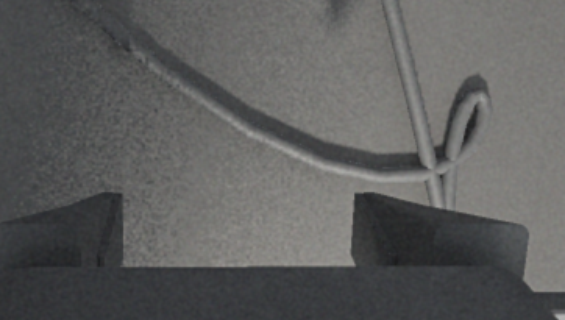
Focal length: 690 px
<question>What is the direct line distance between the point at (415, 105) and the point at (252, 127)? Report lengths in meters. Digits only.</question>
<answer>0.05</answer>
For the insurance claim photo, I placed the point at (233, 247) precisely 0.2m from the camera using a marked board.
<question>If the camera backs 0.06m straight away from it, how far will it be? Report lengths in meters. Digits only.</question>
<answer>0.26</answer>
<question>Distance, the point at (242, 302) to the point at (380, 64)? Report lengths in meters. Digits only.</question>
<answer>0.129</answer>
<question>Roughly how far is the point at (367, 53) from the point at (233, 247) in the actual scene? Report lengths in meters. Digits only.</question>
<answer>0.069</answer>
